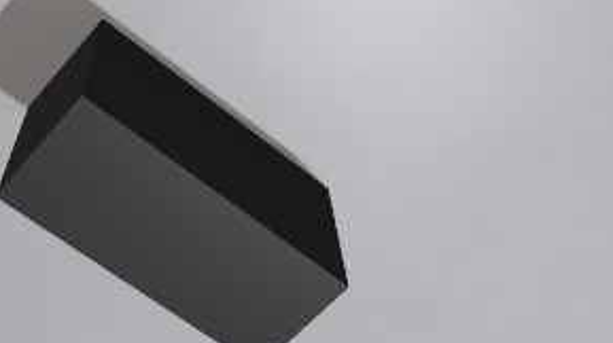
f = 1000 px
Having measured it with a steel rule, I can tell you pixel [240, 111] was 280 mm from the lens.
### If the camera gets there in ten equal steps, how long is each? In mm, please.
28 mm

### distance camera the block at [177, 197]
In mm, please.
236 mm

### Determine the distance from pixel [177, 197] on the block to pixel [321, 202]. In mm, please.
58 mm

